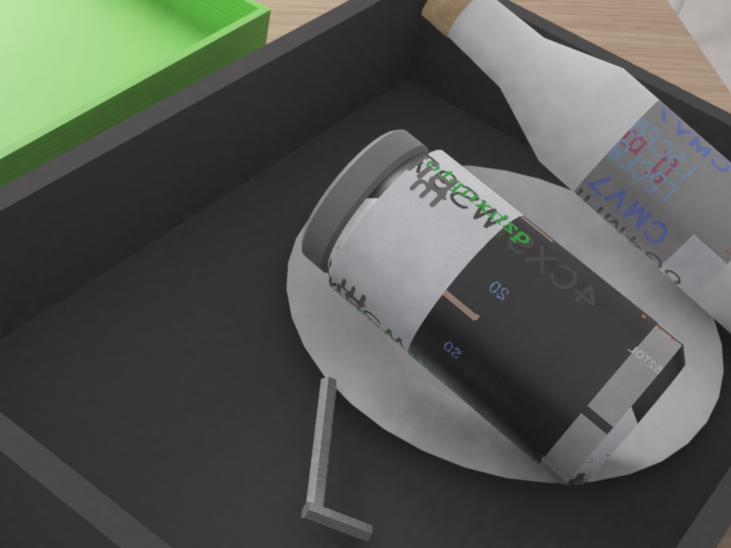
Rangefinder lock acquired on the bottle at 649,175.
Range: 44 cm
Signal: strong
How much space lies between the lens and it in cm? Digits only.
44
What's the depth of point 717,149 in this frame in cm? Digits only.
49
